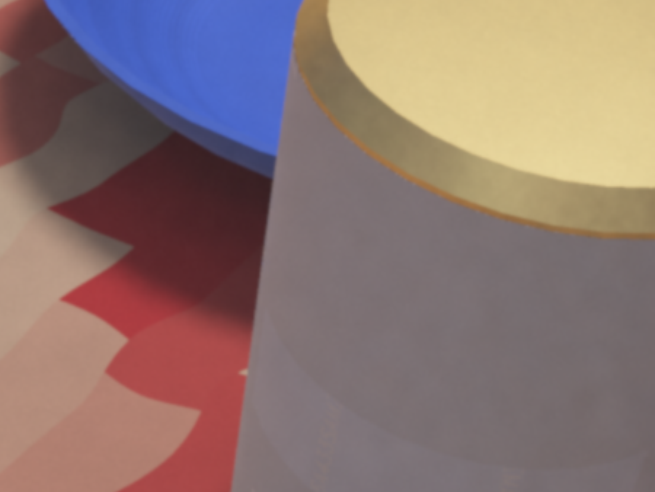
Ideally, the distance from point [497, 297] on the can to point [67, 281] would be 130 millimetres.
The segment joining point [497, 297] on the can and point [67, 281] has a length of 151 millimetres.
